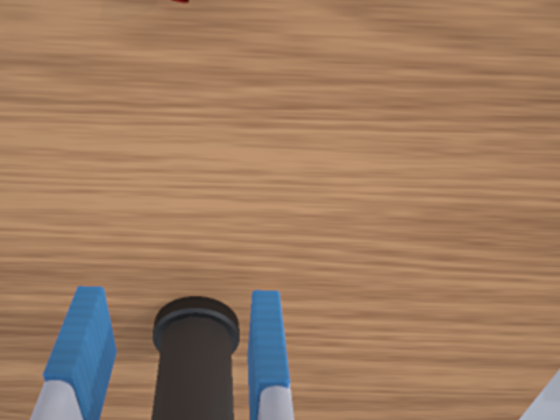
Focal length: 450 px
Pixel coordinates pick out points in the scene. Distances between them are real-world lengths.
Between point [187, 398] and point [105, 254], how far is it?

15 centimetres

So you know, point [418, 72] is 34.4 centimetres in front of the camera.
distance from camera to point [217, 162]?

36 centimetres

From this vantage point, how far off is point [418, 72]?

34.4 centimetres

